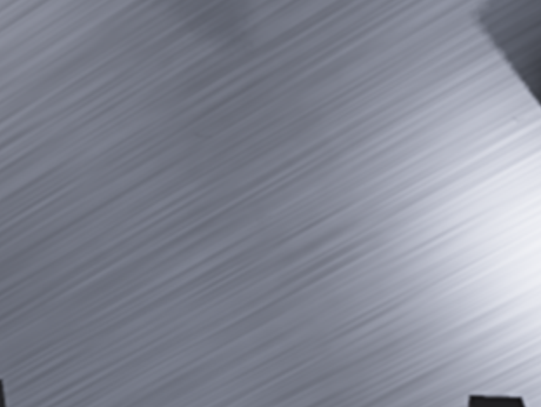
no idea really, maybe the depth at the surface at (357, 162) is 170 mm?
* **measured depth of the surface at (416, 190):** 204 mm
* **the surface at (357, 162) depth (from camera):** 202 mm
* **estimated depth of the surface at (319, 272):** 214 mm
